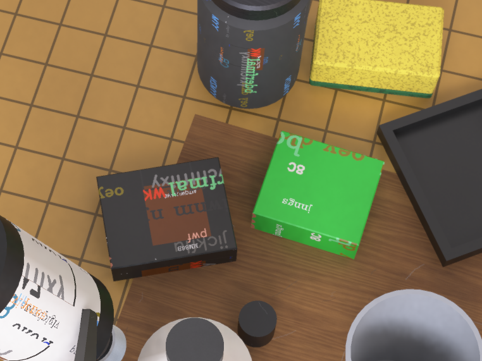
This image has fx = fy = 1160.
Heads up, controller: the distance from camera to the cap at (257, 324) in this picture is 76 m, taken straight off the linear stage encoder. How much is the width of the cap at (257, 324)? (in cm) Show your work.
76 m can't be right, so I'll go by the picture.
Depth ≈ 75.9 cm
Endpoints: (238, 320), (274, 327)
Size in the image = √((274 − 238)² + (327 − 320)²) = 37 px
Real size = depth × size in the image ÷ focal length = 75.9 × 37 ÷ 1160 = 2.4 cm
